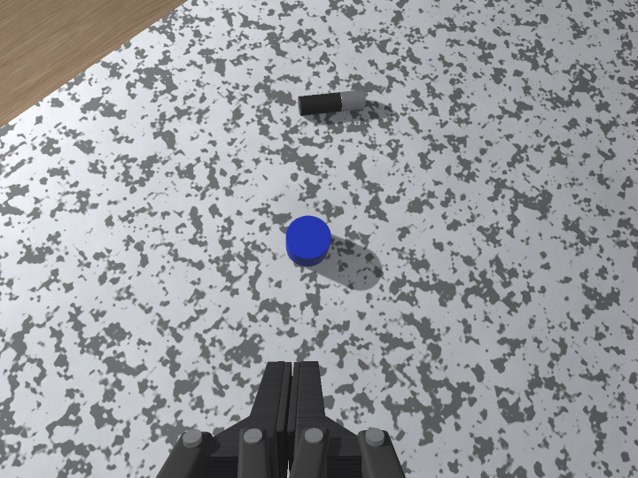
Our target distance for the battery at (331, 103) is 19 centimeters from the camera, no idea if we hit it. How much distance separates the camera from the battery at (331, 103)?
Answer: 31.4 centimeters.
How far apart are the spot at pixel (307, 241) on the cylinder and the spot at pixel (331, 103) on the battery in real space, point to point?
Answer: 11.3 centimeters.
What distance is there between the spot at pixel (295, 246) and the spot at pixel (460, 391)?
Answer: 14.1 centimeters.
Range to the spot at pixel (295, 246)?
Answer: 27 centimeters.
